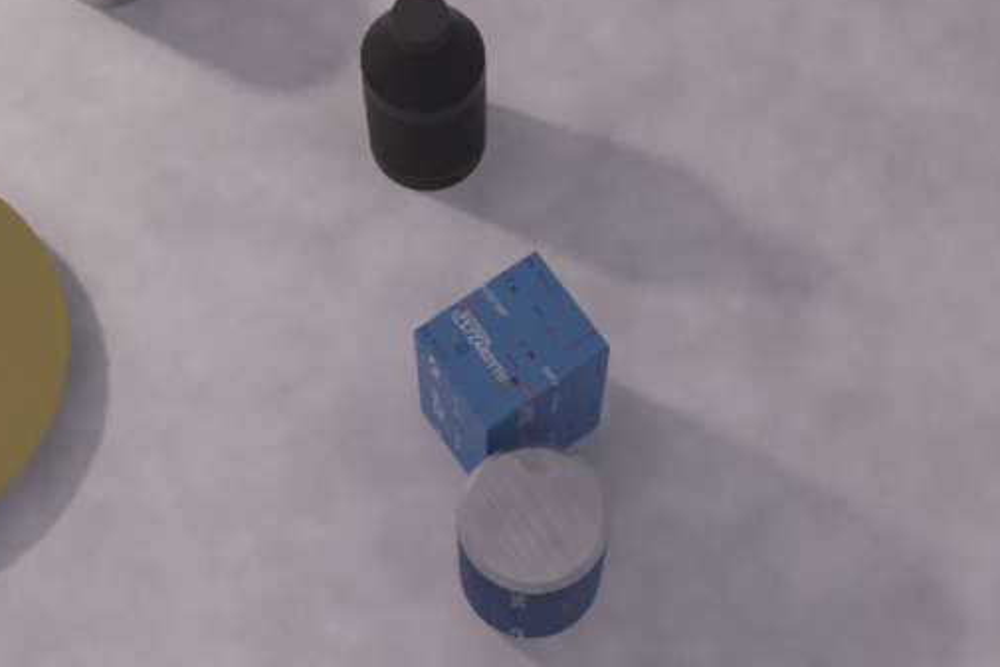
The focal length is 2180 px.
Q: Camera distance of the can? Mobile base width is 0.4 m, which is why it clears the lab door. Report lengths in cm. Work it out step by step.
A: Physical span ~ 7.0 cm
Endpoints: (458, 541), (606, 541)
Span in the image = 606 - 458 = 148 px
Distance from the camera = focal length * physical span / span in the image = 2180 * 7.0 / 148 = 103.1 cm
